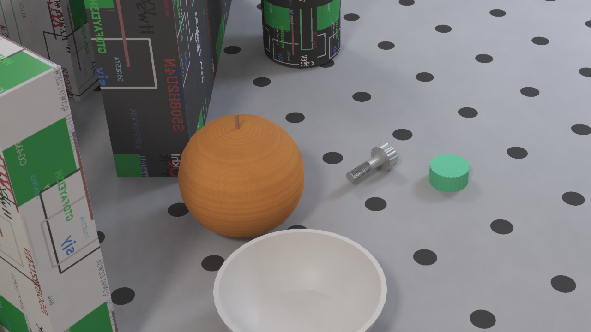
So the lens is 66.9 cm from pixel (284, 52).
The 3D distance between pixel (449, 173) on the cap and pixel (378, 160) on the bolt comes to 4.5 cm.
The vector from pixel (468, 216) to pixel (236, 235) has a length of 14.2 cm.
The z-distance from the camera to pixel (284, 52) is 66.9 cm.
